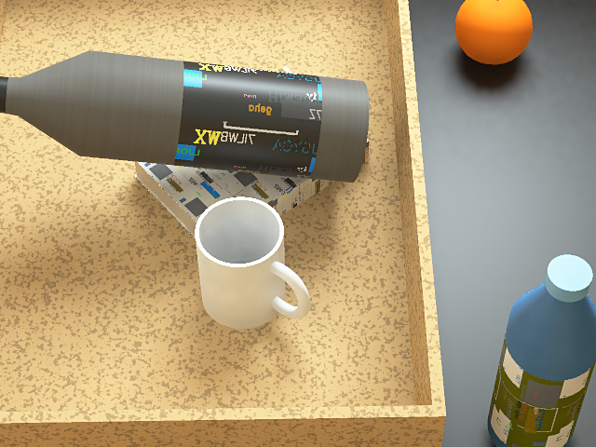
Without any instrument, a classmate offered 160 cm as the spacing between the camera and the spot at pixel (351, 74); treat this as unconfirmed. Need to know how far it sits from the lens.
roughly 127.9 cm
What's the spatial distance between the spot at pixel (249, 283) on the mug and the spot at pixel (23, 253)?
roughly 22.3 cm
